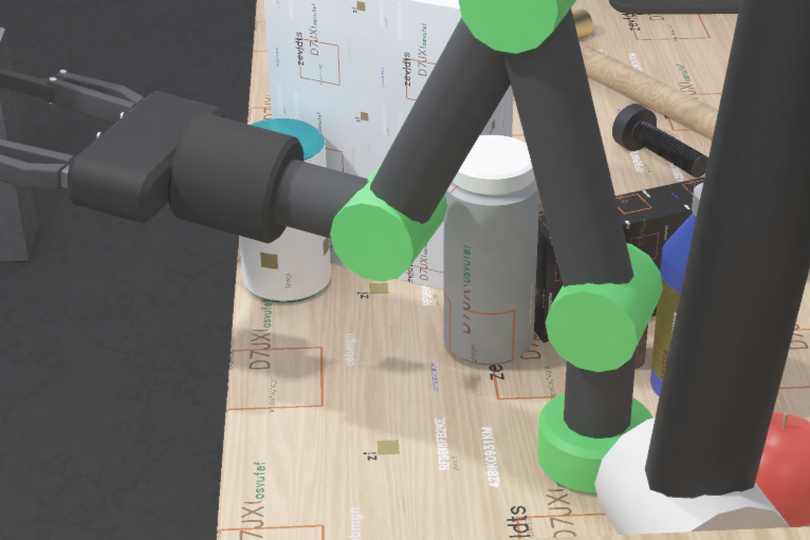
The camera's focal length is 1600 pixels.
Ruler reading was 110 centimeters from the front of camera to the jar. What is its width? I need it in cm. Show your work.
Distance from the camera = 110.0 cm (from the question)
Edges: (444, 248), (536, 252)
Span in pixels = sqrt((536 - 444)^2 + (252 - 248)^2) = 92 px
Physical span = distance from the camera * span in pixels / focal length = 110.0 * 92 / 1600 = 6.3 cm
